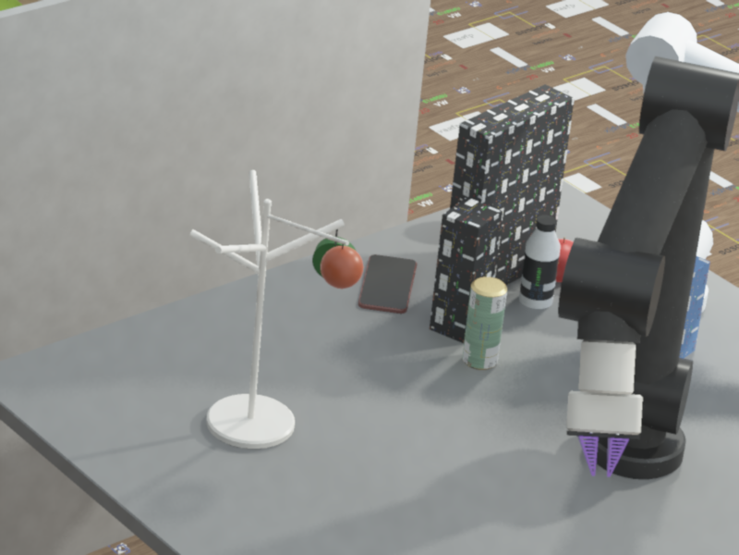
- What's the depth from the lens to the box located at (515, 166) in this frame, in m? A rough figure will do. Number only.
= 4.2
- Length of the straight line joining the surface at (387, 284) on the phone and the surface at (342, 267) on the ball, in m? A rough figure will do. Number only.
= 0.6
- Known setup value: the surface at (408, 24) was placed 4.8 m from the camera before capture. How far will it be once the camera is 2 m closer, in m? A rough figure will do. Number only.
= 2.8
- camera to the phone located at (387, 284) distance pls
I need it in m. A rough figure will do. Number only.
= 4.3
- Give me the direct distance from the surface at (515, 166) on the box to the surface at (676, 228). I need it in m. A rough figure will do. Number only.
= 0.5
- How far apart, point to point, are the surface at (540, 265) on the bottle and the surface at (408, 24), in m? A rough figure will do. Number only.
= 0.7
